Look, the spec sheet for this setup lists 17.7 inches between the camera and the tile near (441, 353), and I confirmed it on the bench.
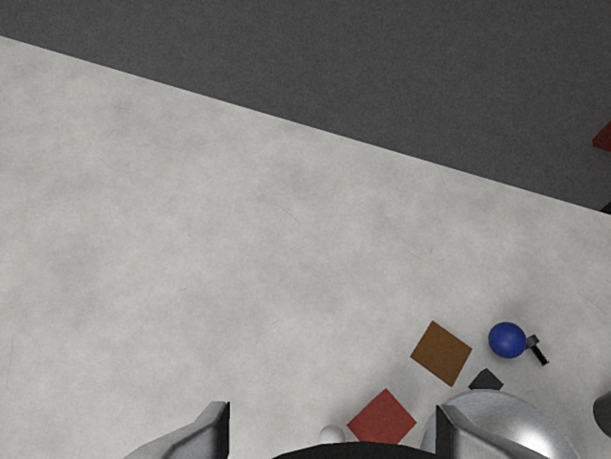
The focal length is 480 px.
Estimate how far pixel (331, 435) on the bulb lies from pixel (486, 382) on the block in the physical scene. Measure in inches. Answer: 6.1
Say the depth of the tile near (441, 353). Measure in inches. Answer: 17.7
